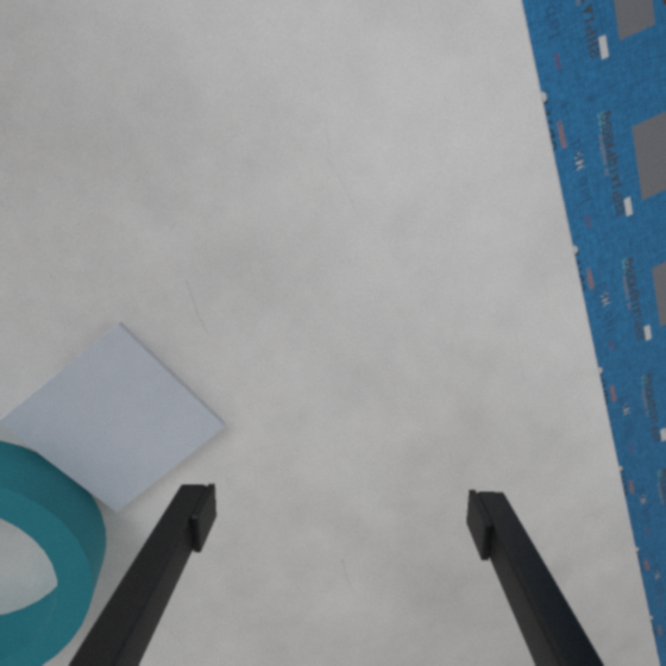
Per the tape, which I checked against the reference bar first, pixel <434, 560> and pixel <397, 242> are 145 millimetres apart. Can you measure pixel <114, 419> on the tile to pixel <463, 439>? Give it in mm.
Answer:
Straight line: 132 millimetres.
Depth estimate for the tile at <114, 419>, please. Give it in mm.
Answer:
Depth: 159 millimetres.
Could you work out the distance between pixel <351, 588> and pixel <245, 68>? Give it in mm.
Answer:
204 millimetres
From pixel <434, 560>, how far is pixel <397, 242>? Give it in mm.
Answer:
Straight line: 145 millimetres.
